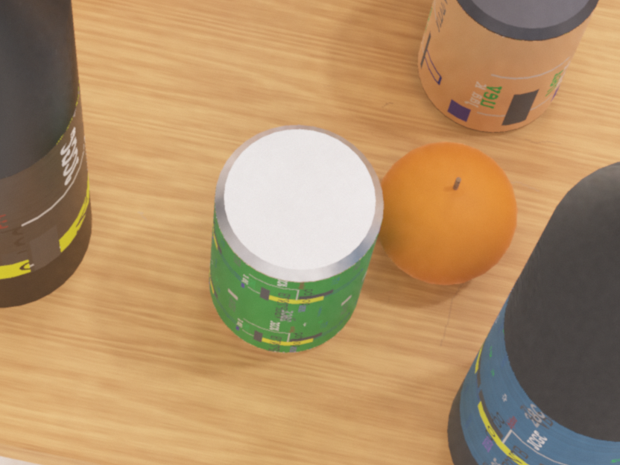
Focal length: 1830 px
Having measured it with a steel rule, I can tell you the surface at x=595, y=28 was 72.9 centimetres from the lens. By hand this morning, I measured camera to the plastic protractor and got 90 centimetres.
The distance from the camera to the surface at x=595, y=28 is 72.9 centimetres.
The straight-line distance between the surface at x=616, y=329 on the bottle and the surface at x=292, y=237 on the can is 14.6 centimetres.
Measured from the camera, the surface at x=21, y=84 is 51.2 centimetres away.
